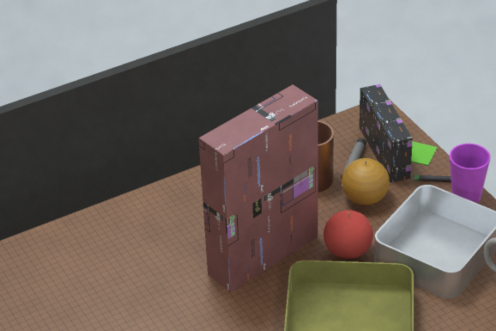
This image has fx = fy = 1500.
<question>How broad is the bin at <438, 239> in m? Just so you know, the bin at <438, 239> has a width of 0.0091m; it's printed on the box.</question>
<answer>About 0.17m, going by the photo. Is 0.0091m a typo?</answer>
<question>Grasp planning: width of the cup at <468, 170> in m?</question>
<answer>0.06m</answer>
